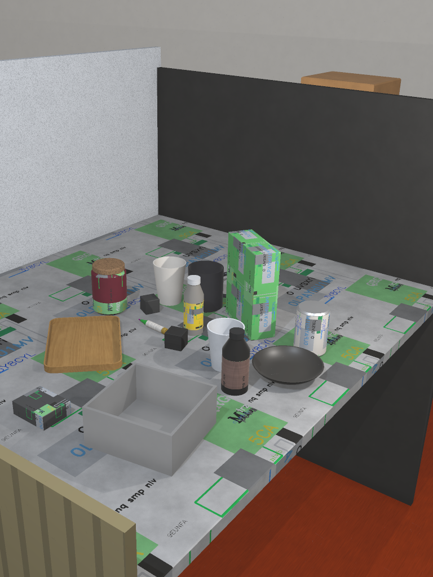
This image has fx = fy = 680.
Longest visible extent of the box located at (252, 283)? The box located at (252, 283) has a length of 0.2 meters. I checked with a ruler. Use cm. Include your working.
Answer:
True size = 20.0 cm, as given
Answer: 20.0 cm
